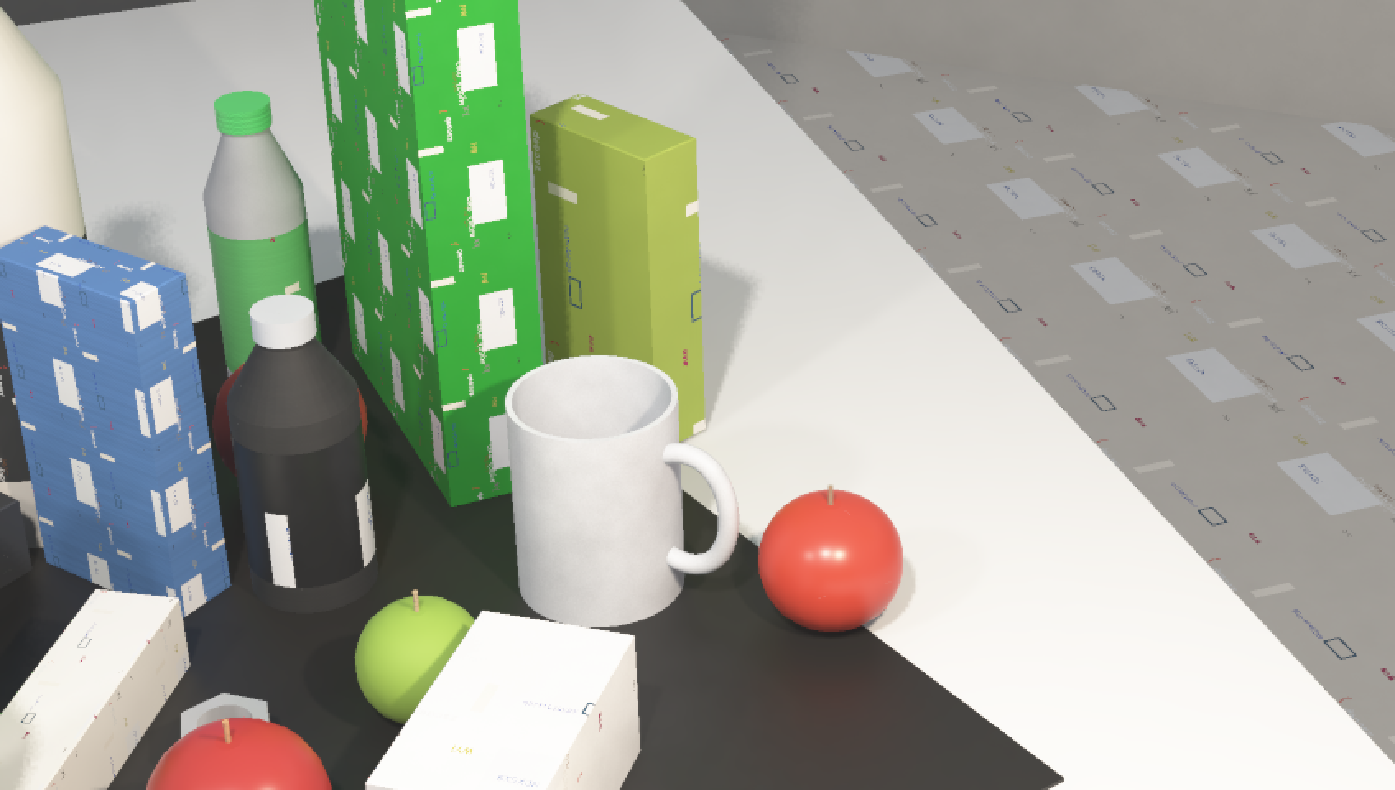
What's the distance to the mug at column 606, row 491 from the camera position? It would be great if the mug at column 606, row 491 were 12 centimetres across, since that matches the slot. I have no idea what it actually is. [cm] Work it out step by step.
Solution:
Physical span ≈ 10.5 cm
Opposite edges: (514, 497), (729, 481)
Apparent span = sqrt((729 - 514)^2 + (497 - 481)^2) = 216 px
Focal length ≈ 2530 px
Depth = focal length * physical span / apparent span = 2530 * 10.5 / 216 = 123.0 cm
